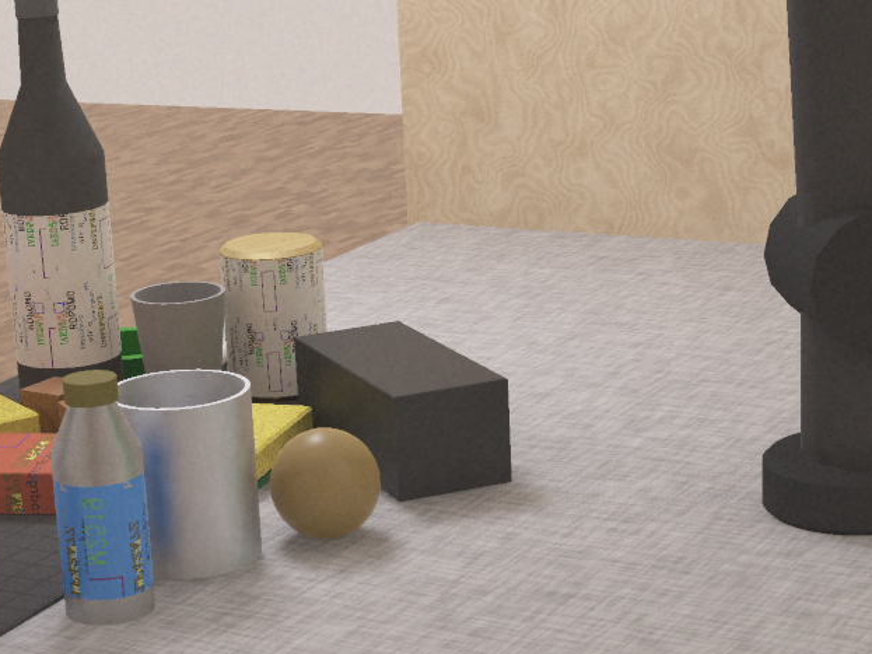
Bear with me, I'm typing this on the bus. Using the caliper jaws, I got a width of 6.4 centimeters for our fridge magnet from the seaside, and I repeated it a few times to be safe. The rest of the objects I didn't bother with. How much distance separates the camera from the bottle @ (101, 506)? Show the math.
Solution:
Physical size ≈ 5.0 cm
Edge pixels: (54, 501), (145, 493)
Apparent size = √((145 − 54)² + (501 − 493)²) = 91 px
Focal length ≈ 2430 px
Depth = focal length × physical size ÷ apparent size = 2430 × 5.0 ÷ 91 = 133.5 cm
